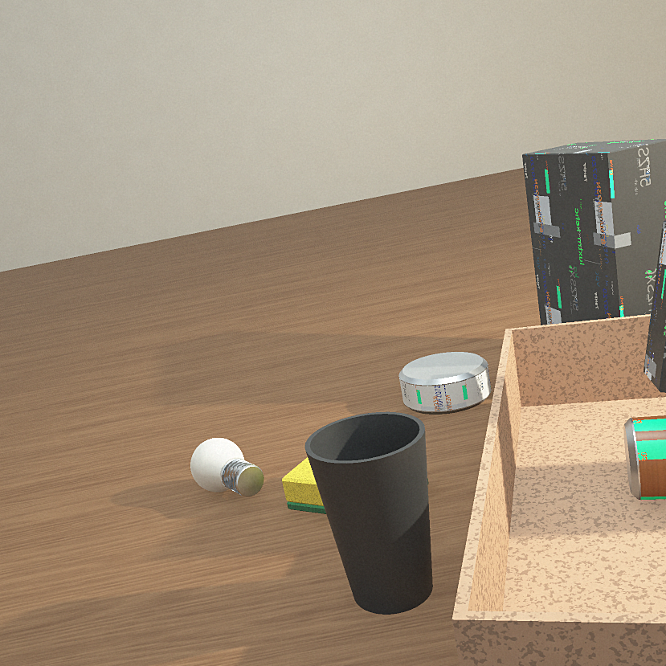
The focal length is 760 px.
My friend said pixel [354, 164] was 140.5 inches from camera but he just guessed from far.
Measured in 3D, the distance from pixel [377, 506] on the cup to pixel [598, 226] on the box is 14.4 inches.
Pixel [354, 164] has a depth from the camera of 110.1 inches.
